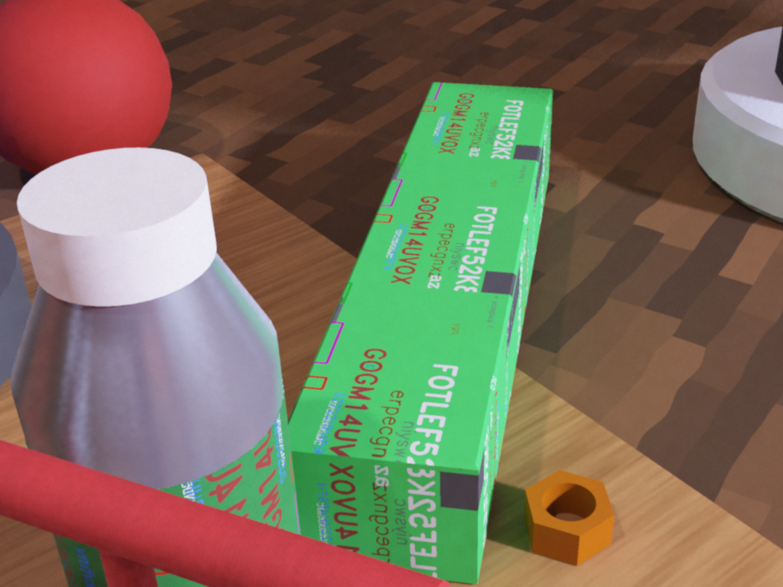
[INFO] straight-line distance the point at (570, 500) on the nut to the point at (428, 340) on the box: 2.1 inches
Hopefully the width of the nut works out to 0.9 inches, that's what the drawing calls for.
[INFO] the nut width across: 0.8 inches
